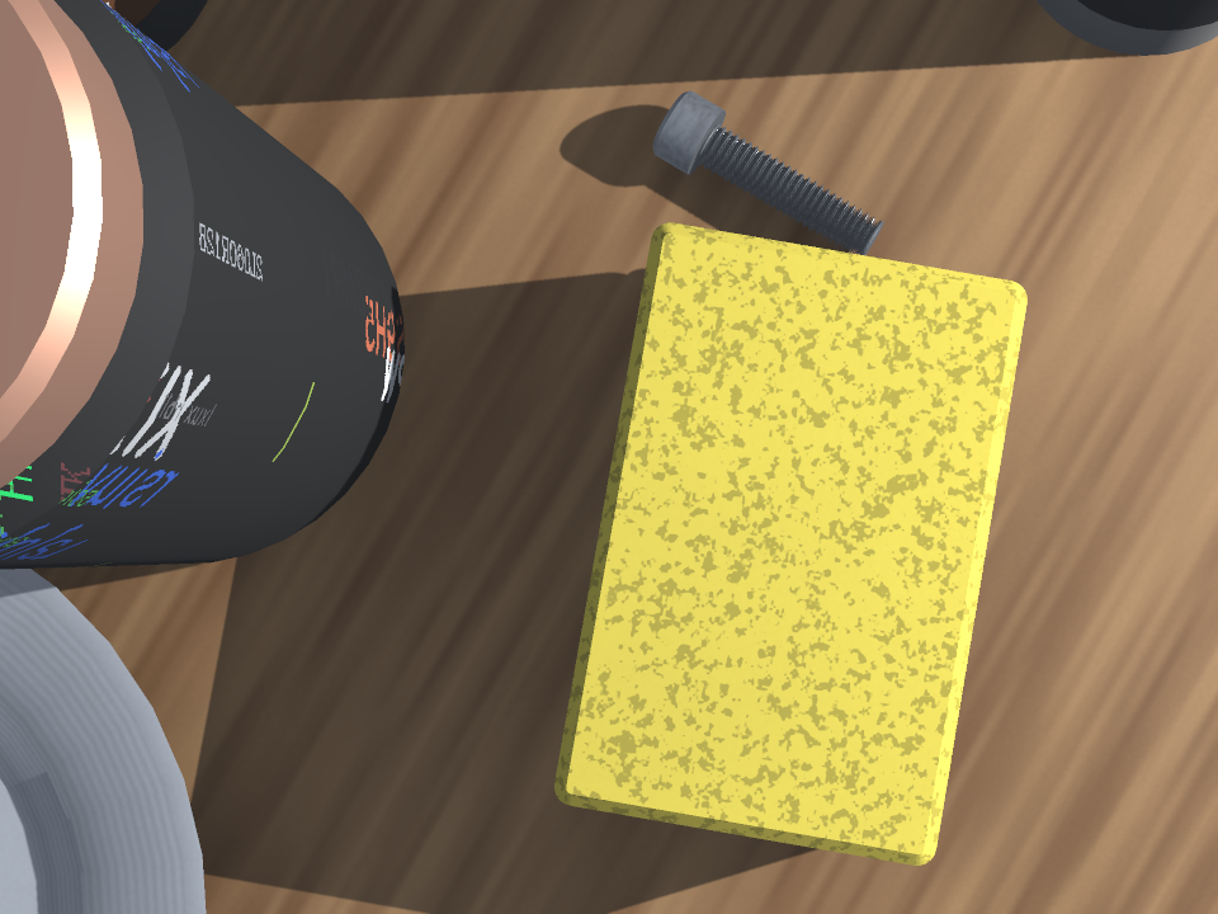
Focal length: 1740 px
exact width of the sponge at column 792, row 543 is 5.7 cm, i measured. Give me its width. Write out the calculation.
Real size = 5.7 cm, as given
No estimate is needed, so the answer is 5.7 cm.
